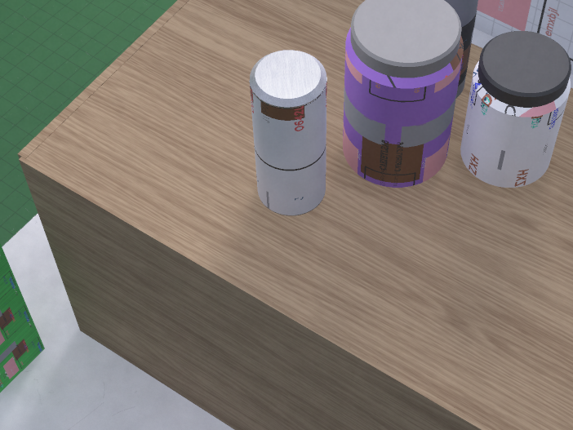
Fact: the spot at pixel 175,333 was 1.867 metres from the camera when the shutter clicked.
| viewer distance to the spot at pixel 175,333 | 1.867 metres |
